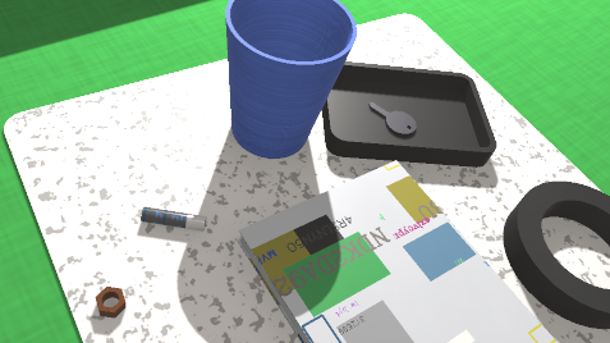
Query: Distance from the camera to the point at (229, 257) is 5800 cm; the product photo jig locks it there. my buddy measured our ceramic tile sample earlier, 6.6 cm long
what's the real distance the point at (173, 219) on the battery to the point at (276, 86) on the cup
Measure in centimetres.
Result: 11.6 cm
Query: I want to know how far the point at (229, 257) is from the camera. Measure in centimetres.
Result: That 5800 cm doesn't fit this picture. I'd estimate 39.2 cm.
